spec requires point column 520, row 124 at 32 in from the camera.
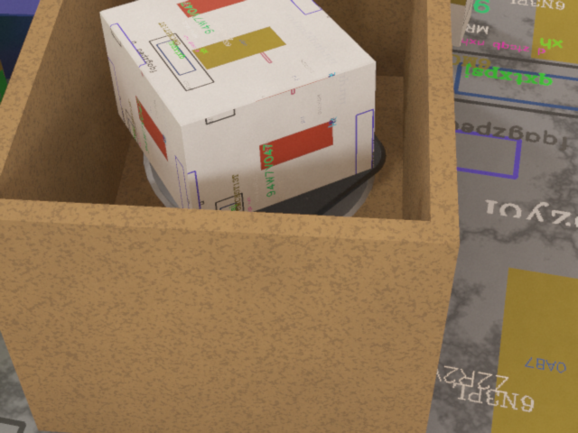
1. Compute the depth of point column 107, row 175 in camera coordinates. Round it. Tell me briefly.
Relative to the camera, point column 107, row 175 sits at a depth of 25 in.
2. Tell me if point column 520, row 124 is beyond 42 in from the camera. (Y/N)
N.
